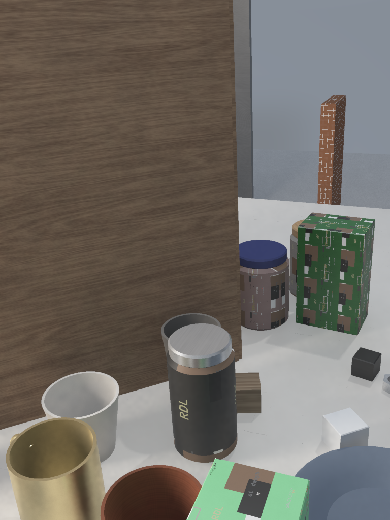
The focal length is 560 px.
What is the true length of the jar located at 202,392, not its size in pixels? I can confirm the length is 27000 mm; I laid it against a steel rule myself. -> That 27000 mm doesn't fit this picture. I'd estimate 150 mm.
